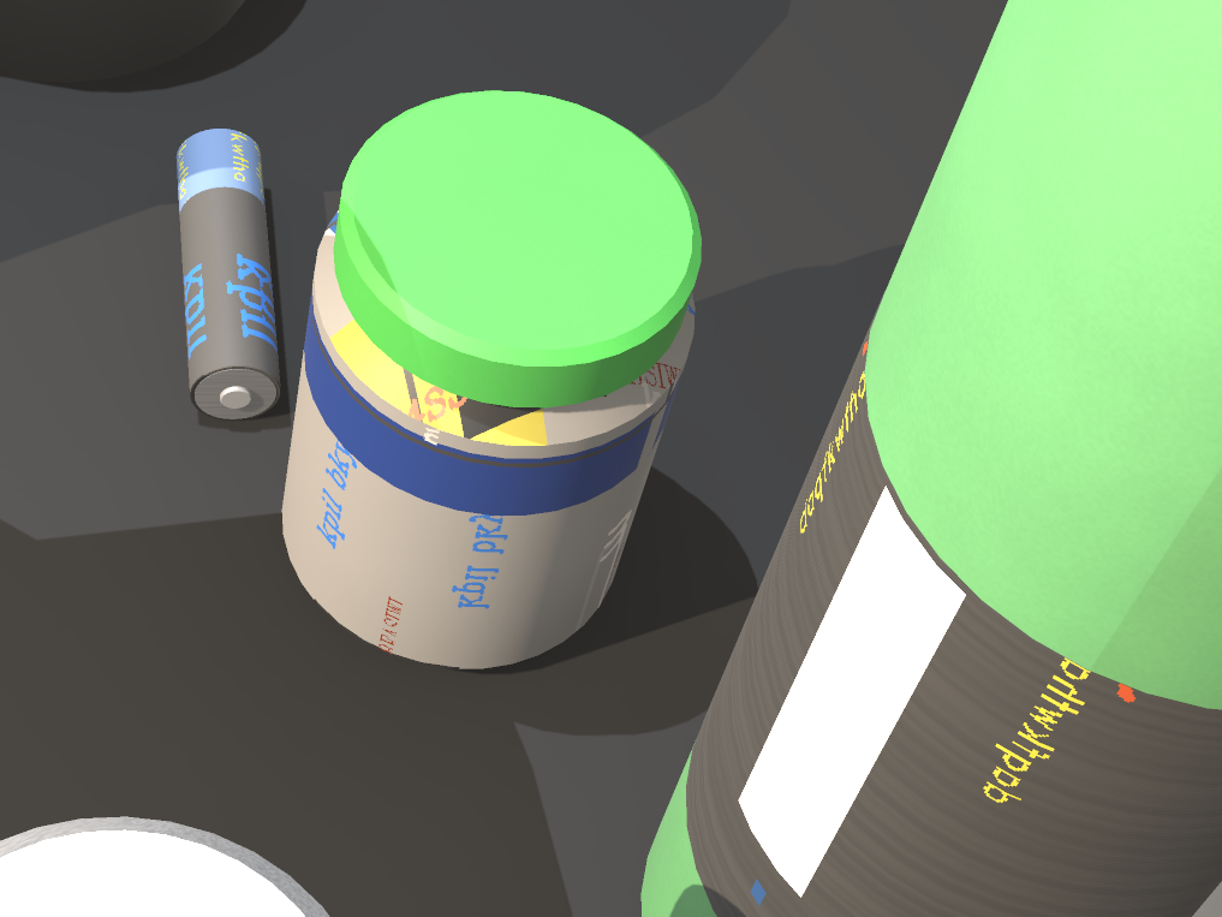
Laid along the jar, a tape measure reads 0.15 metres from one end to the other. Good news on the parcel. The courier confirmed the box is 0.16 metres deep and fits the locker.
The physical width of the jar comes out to 0.09 metres.
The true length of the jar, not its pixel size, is 0.15 metres.
